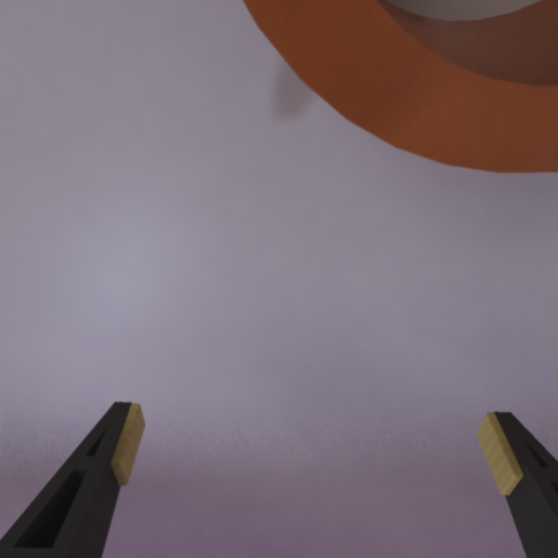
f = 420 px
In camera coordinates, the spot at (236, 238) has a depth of 138 mm.
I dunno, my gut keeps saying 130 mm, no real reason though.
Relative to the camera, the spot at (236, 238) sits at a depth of 138 mm.
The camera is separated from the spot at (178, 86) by 107 mm.
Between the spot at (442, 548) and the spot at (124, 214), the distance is 336 mm.
